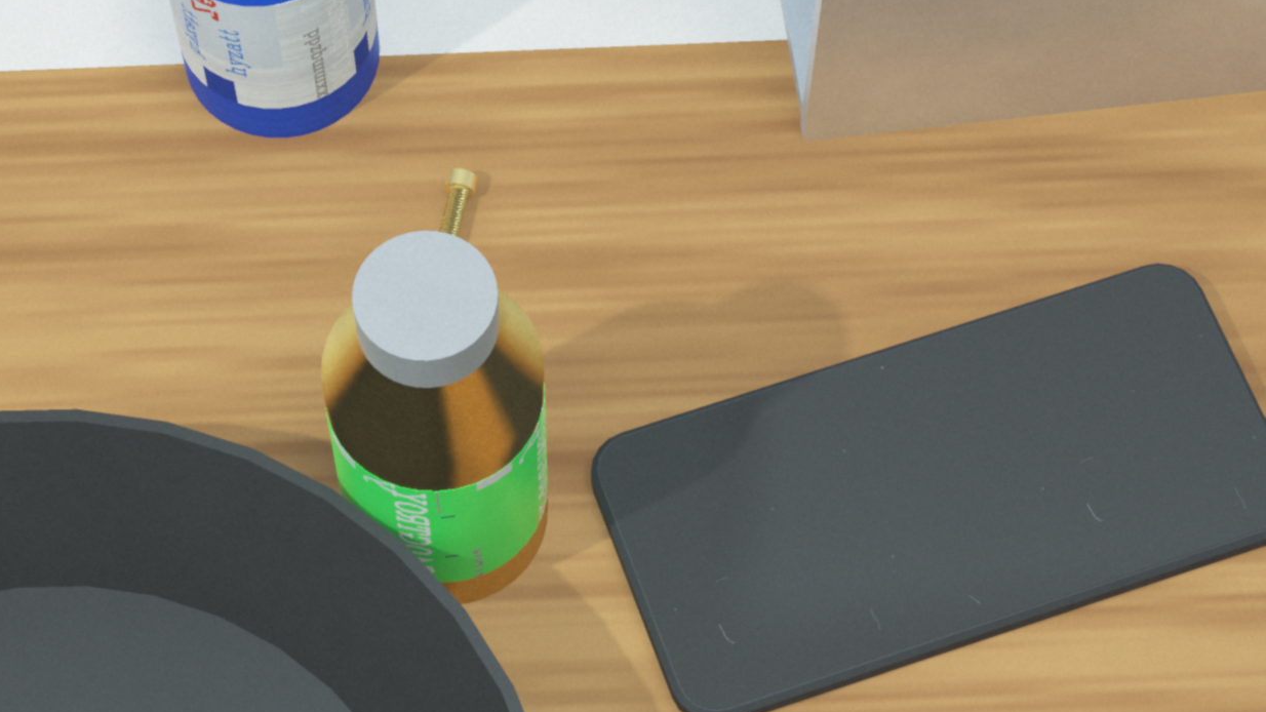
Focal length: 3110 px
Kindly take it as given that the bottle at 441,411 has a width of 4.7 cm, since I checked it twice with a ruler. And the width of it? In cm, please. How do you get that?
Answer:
Physical span: about 4.7 cm (from the question)
So the width is 4.7 cm.
